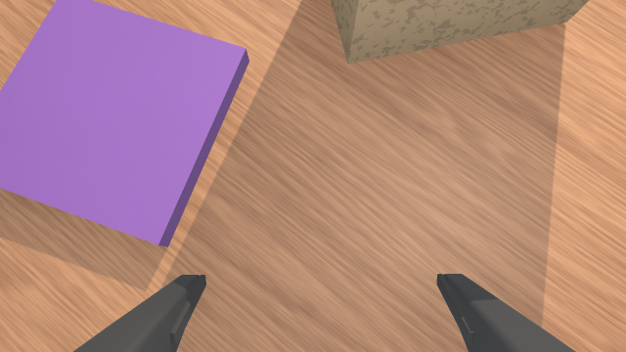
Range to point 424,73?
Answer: Close to 0.15 metres.
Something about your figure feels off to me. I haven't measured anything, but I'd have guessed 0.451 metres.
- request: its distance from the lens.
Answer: 0.15 metres from the camera.
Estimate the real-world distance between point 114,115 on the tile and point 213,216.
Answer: Roughly 0.05 metres.
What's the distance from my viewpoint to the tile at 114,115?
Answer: Depth: 0.135 metres.
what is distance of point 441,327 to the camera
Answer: 0.126 metres.
